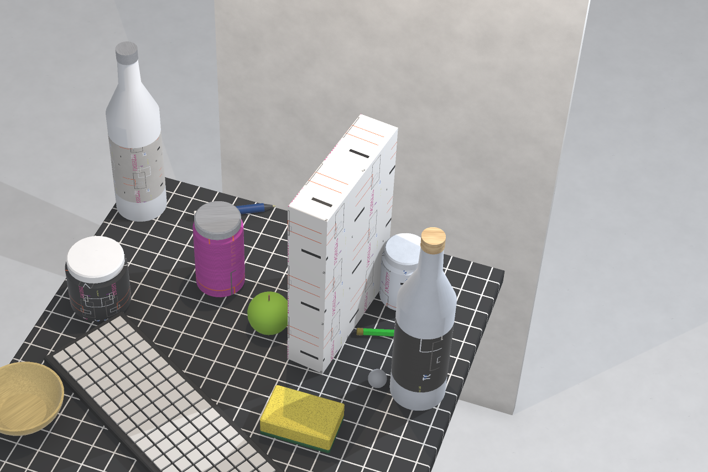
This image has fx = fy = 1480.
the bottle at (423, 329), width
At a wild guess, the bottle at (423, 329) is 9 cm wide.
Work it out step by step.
Depth ≈ 188.3 cm
Endpoints: (395, 315), (453, 321)
Size in the image = √((453 − 395)² + (321 − 315)²) = 58 px
True size = depth × size in the image ÷ focal length = 188.3 × 58 ÷ 1480 = 7.4 cm
